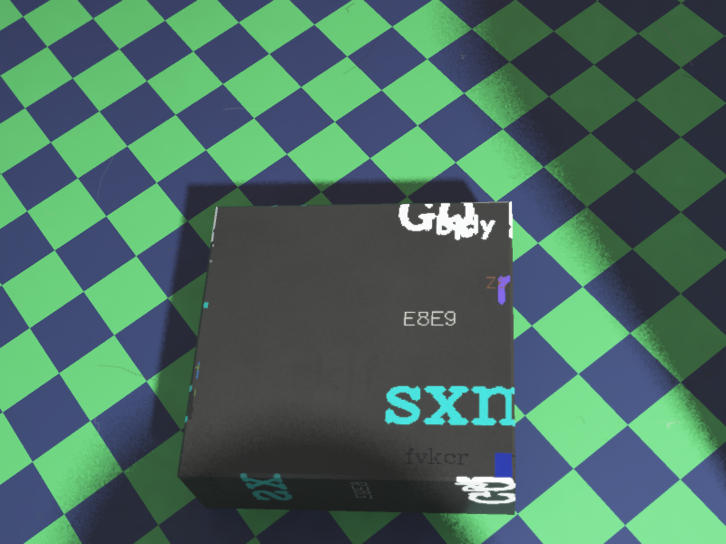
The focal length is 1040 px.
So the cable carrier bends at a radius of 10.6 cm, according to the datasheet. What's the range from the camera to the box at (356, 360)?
26.3 cm
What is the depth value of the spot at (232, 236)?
28.5 cm
